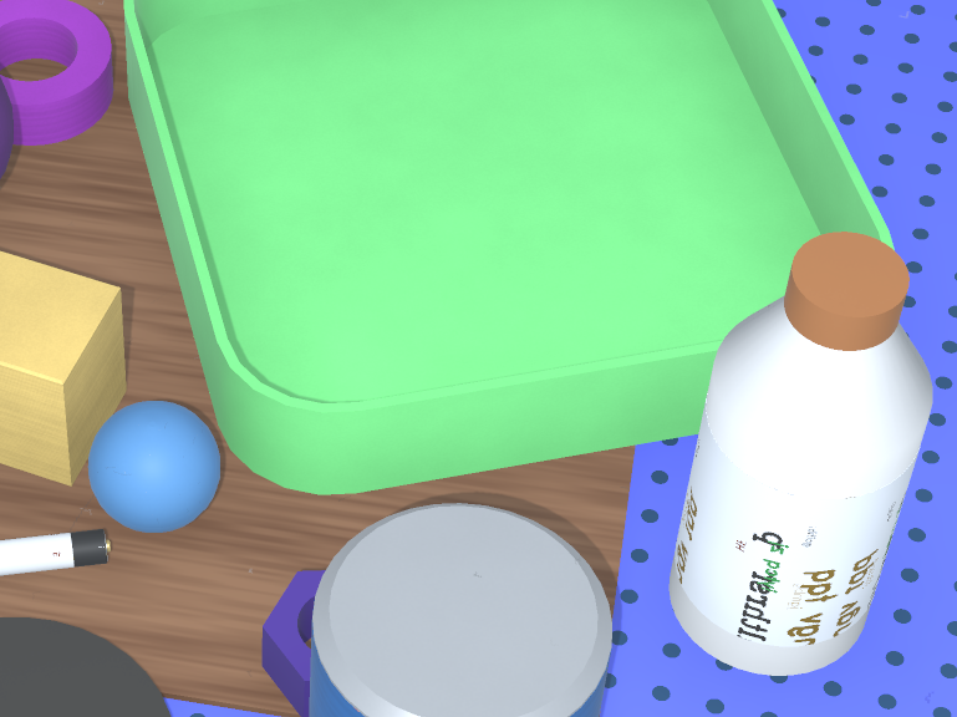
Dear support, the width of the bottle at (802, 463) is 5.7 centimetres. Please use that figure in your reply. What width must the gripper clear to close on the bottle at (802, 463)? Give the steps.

Physical size ≈ 5.7 cm (as stated)
Answer: 5.7 cm
